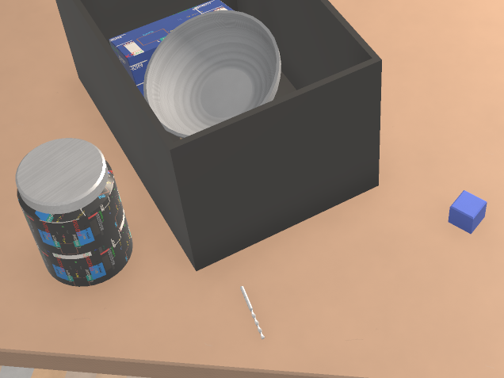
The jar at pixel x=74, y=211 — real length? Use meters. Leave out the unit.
0.137

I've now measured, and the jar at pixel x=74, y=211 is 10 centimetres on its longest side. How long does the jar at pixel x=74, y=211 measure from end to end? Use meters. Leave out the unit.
0.1

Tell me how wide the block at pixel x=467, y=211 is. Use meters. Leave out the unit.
0.024

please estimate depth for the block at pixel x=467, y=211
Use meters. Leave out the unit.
0.682

